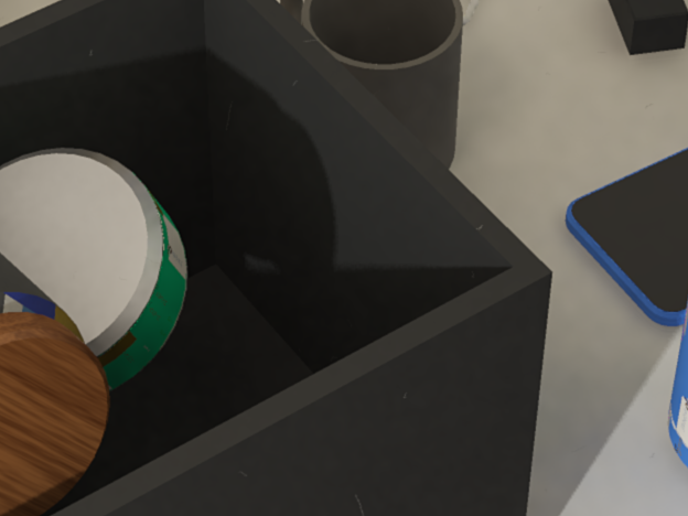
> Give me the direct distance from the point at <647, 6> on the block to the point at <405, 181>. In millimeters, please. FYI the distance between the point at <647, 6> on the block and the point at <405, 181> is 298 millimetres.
298
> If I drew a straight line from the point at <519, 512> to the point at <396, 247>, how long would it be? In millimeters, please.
106
